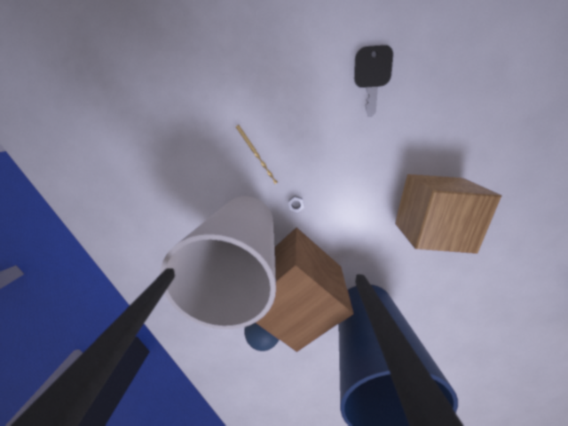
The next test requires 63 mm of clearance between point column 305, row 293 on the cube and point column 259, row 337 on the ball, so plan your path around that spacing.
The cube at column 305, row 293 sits 195 mm from the camera.
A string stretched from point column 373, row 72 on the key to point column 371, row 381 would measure 260 mm.
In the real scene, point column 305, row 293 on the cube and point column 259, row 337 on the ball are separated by 93 mm, point to point.
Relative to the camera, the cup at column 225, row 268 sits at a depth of 214 mm.
